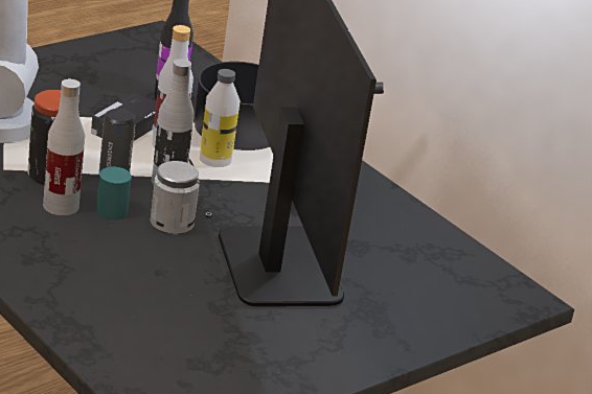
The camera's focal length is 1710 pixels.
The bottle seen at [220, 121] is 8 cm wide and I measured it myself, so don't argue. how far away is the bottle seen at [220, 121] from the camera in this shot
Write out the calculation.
Real size = 8.0 cm (as stated)
Edges: (204, 116), (236, 120)
Size in pixels = √((236 − 204)² + (120 − 116)²) = 32 px
Depth = focal length × real size ÷ size in pixels = 1710 × 8.0 ÷ 32 = 427.5 cm
